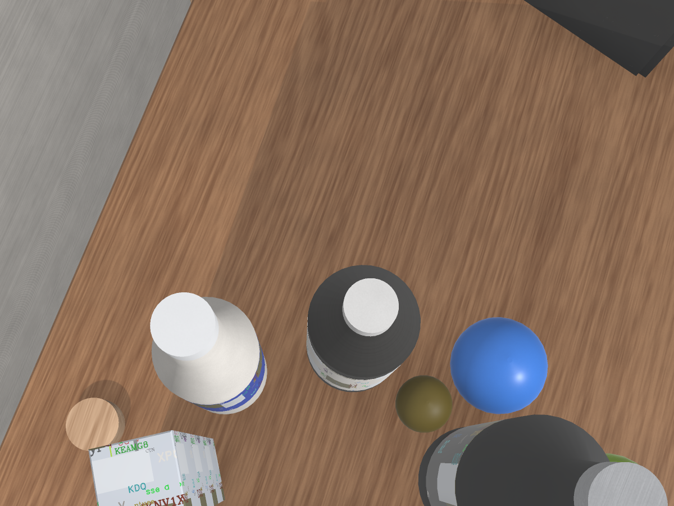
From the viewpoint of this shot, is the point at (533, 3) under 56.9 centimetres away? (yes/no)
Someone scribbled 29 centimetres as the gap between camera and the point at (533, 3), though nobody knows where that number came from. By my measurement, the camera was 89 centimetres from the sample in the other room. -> No.
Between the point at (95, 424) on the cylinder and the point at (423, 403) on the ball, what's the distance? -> 22.5 centimetres.
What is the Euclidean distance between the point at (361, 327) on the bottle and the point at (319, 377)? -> 17.1 centimetres.
